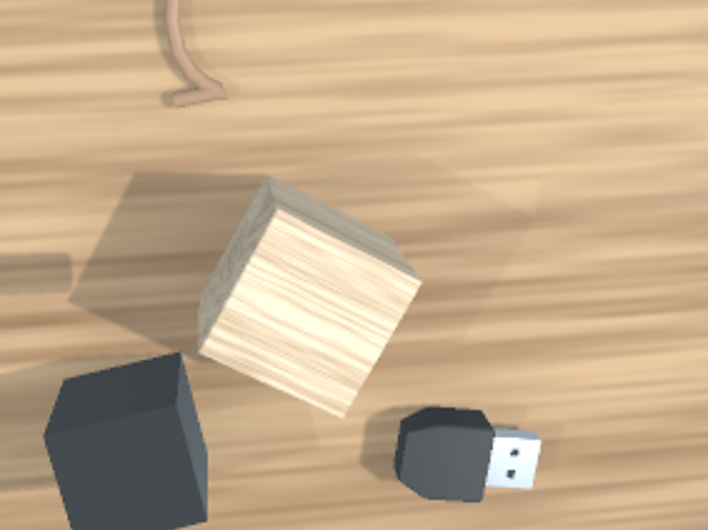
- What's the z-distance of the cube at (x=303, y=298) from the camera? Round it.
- 0.17 m
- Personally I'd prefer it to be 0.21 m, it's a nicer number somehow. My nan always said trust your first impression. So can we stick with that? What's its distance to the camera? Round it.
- 0.17 m
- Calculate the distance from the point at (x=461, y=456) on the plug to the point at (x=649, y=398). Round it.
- 0.05 m
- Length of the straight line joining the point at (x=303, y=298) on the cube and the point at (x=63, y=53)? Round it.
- 0.07 m
